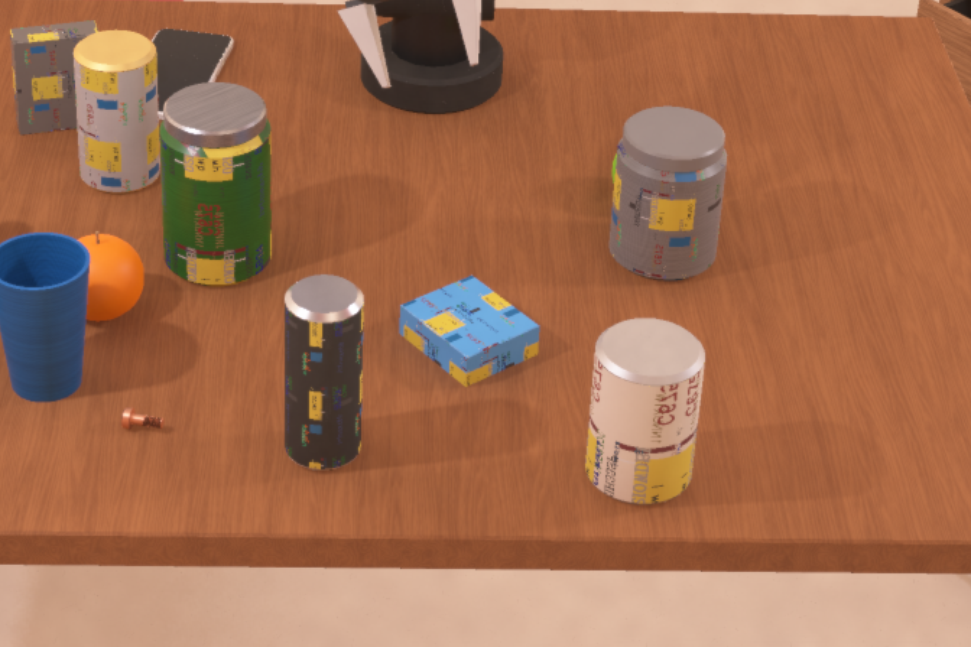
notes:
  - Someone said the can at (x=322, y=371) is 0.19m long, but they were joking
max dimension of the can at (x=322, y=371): 0.14m
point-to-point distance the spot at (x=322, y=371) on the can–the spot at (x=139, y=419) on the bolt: 0.16m
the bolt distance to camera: 1.6m
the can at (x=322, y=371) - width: 0.05m
